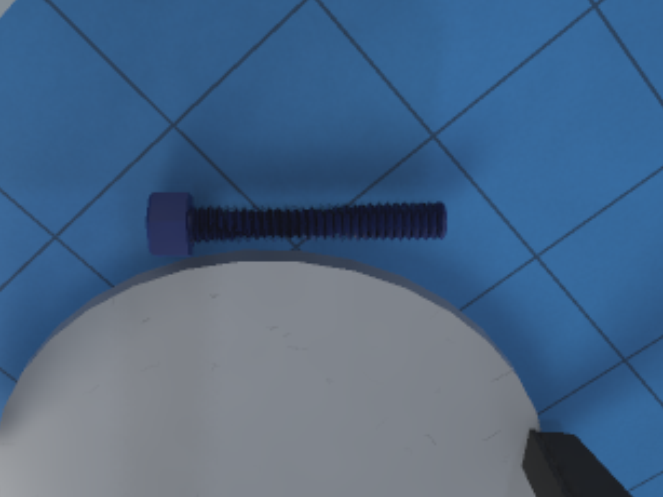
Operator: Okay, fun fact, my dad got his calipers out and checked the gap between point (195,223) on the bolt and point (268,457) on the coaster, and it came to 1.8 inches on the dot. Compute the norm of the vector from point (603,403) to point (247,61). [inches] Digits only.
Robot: 3.2
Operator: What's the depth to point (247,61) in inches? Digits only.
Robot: 3.5
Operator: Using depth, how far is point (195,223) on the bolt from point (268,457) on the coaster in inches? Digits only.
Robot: 1.8
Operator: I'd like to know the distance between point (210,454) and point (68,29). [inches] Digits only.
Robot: 2.8
